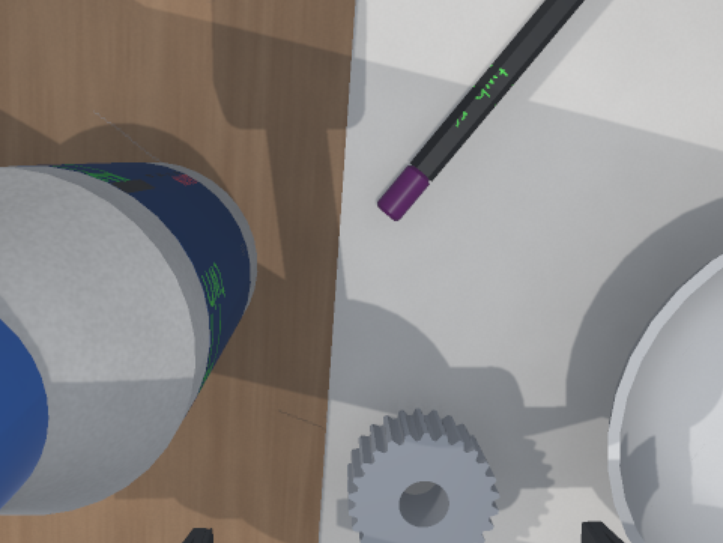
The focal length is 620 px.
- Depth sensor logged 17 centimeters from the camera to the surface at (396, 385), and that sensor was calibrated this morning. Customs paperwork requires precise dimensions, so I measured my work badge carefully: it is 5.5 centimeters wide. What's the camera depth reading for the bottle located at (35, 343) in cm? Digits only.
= 6.9
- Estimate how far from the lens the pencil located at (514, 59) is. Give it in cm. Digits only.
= 14.9
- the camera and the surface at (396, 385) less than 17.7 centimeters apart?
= yep
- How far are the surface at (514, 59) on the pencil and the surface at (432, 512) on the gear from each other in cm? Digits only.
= 11.8
